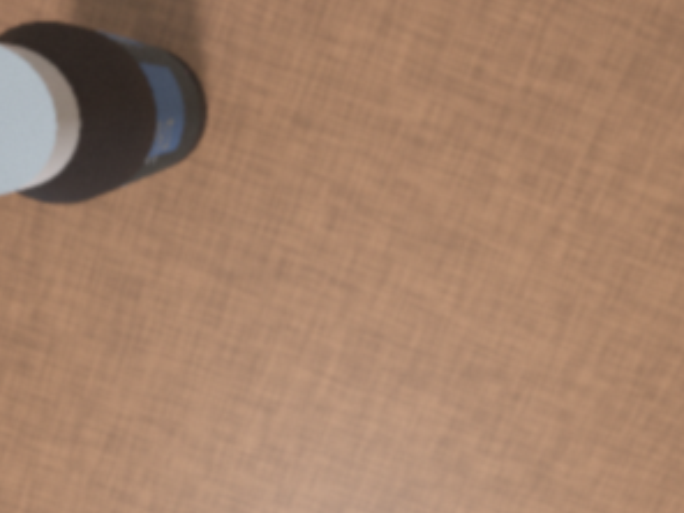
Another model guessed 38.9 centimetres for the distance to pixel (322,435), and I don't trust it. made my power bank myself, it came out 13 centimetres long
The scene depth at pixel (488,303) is 28.3 centimetres.
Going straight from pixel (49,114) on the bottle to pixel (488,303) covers 18.4 centimetres.
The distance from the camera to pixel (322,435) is 29.5 centimetres.
